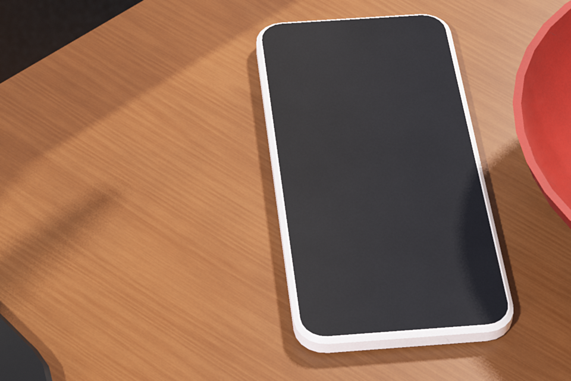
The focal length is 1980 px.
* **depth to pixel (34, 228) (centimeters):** 71.3
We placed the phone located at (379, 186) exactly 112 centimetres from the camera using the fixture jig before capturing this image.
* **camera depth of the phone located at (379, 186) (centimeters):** 112
